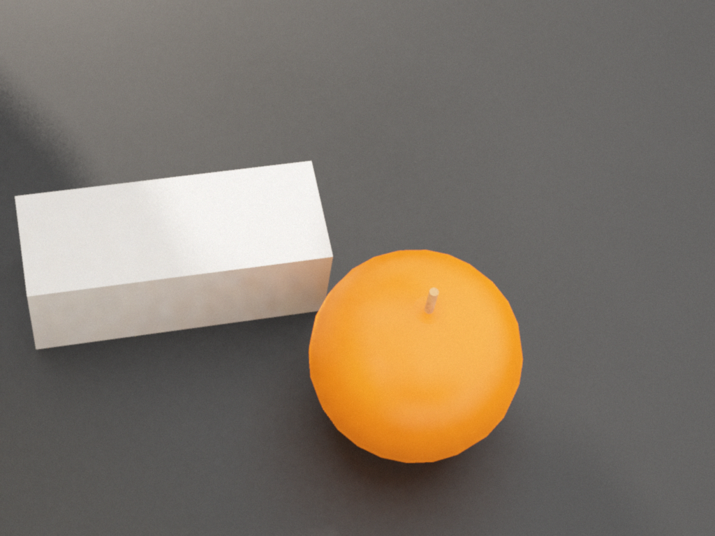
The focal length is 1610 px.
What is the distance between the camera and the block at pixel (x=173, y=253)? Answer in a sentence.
The block at pixel (x=173, y=253) sits 45.7 cm from the camera.

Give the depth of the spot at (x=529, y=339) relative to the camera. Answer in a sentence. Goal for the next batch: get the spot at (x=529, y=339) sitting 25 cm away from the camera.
Relative to the camera, the spot at (x=529, y=339) sits at a depth of 49.3 cm.

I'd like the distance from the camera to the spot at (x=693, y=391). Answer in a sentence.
Relative to the camera, the spot at (x=693, y=391) sits at a depth of 49 cm.

